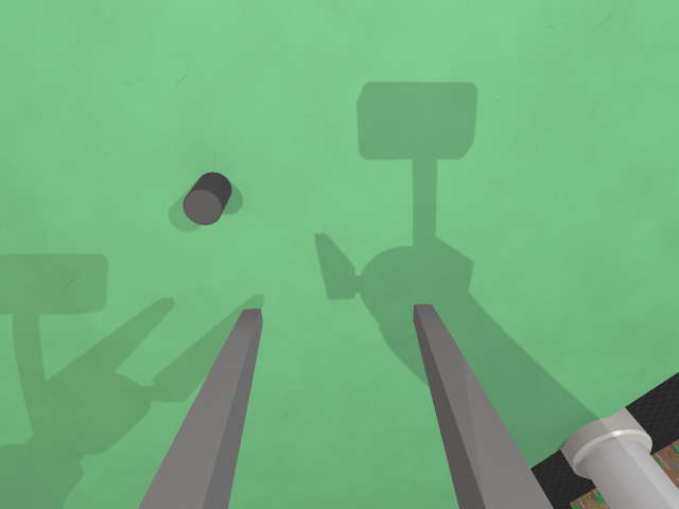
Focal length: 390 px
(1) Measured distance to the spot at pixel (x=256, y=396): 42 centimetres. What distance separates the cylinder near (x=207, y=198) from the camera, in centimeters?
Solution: 26.4
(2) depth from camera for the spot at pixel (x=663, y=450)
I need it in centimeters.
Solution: 219.7
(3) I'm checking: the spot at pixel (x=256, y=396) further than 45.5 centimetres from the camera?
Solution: no
